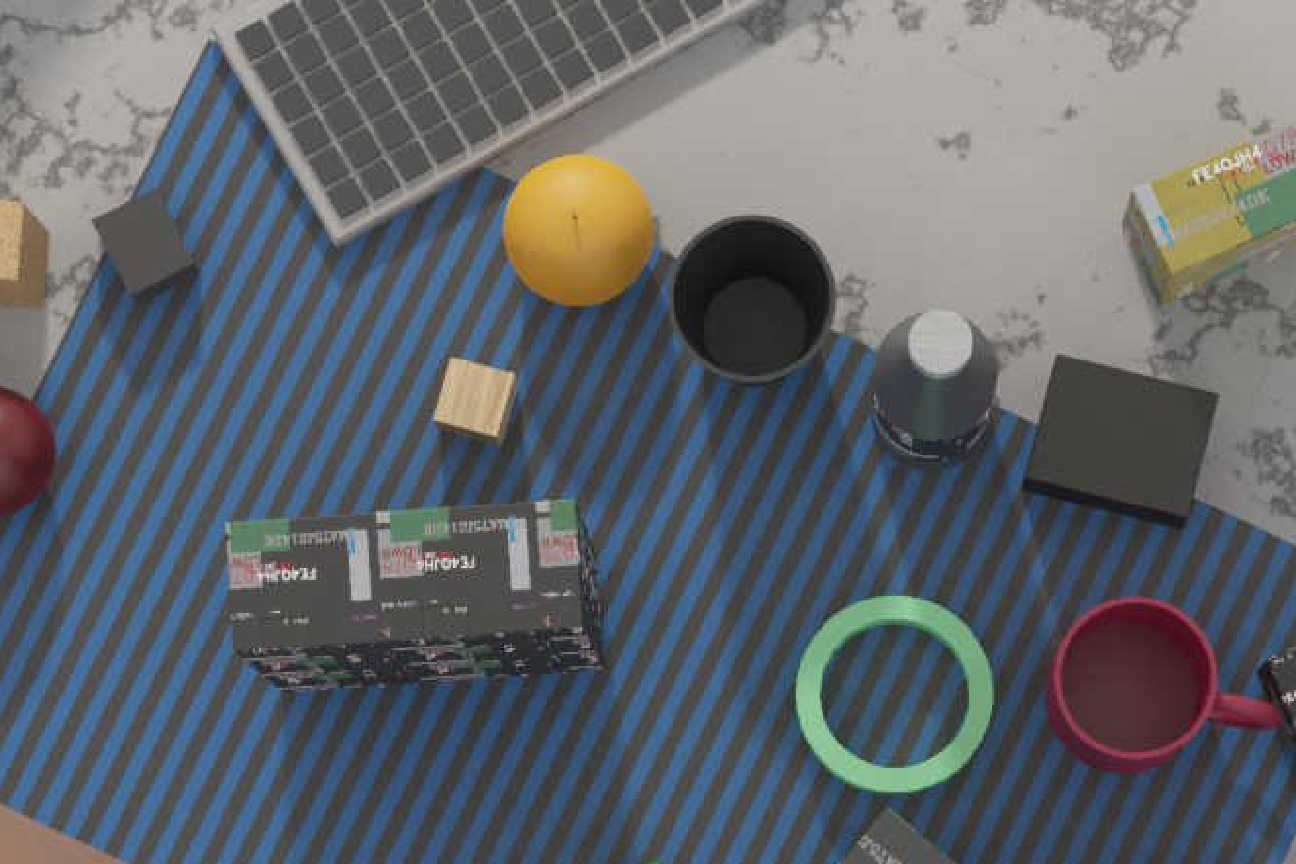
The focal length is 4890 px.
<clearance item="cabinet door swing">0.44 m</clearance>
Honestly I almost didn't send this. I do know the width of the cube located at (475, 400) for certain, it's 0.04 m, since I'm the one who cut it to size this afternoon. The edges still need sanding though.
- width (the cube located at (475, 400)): 0.04 m
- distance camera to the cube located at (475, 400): 2.77 m
